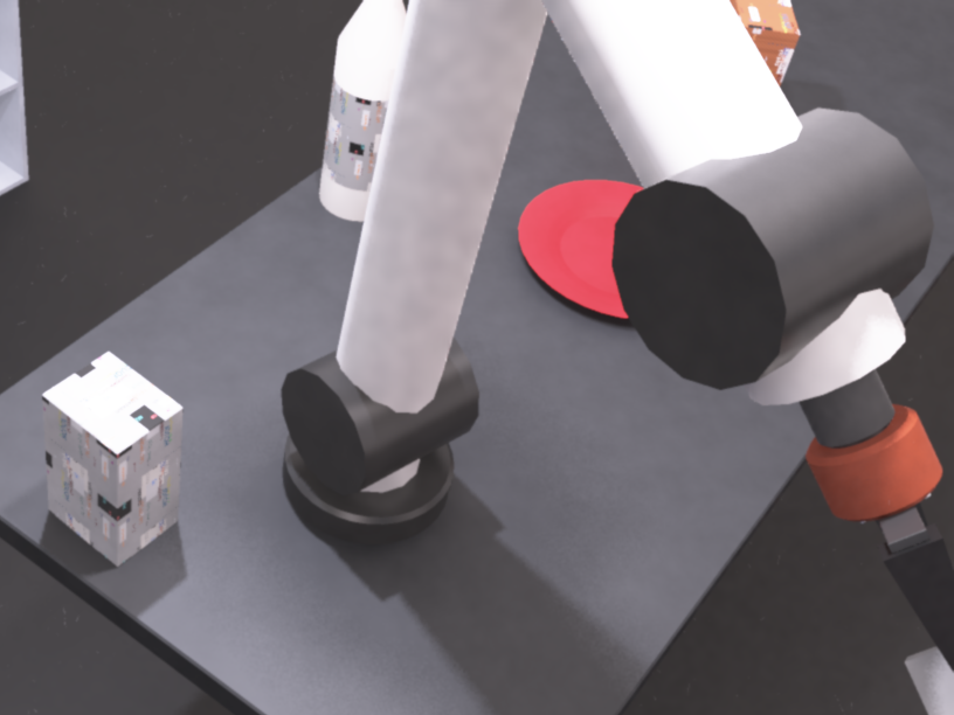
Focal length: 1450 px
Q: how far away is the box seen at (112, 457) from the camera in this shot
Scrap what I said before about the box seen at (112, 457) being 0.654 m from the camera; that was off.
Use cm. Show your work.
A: True size ≈ 10.6 cm
Endpoints: (46, 463), (180, 455)
Apparent size = sqrt((180 - 46)^2 + (463 - 455)^2) = 134 px
Depth = focal length * true size / apparent size = 1450 * 10.6 / 134 = 114.7 cm
